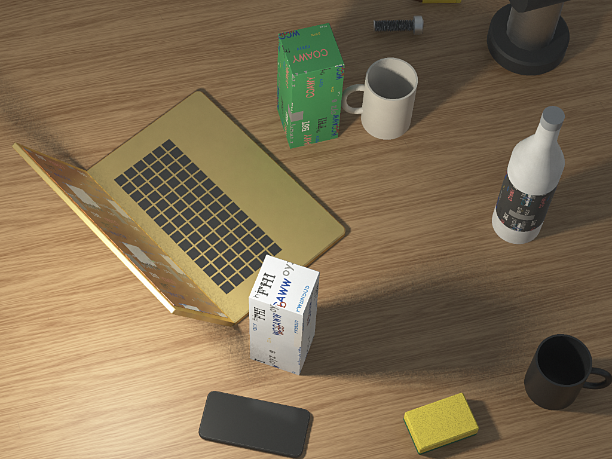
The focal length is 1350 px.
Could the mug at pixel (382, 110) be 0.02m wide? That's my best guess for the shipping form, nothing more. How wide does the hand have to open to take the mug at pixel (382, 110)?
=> 0.12m
